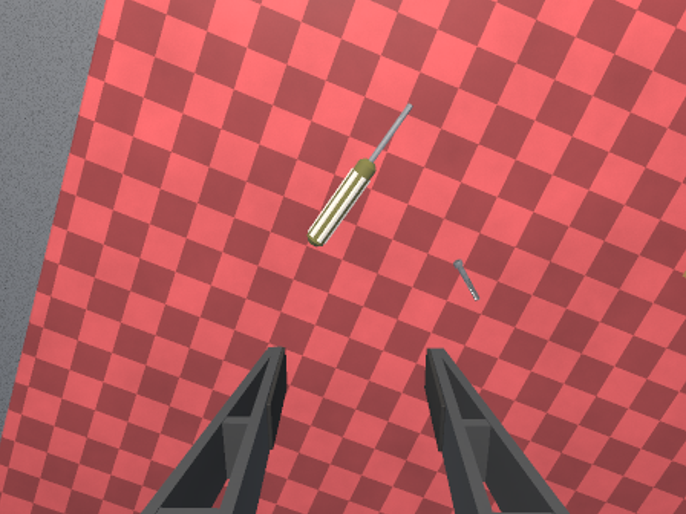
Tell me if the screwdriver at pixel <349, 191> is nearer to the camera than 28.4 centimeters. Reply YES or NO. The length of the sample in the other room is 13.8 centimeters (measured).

NO.

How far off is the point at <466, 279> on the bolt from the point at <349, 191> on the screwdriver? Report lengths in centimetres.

Around 9.7 centimeters.

